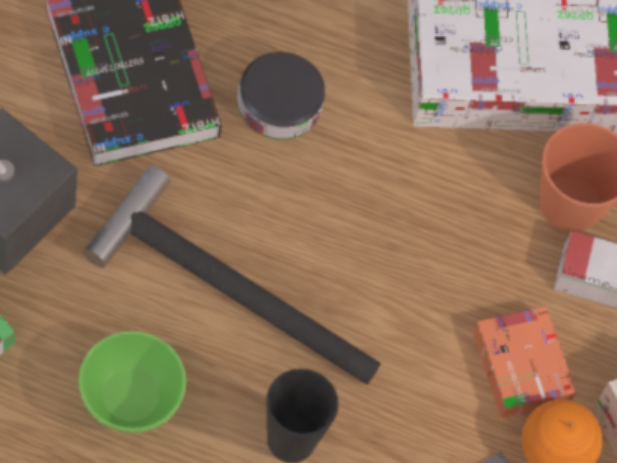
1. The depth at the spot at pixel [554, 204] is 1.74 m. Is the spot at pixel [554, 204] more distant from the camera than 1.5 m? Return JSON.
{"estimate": true}
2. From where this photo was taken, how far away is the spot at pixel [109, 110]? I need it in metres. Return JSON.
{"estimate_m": 1.75}
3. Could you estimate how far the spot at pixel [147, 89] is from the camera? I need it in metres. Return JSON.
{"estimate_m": 1.77}
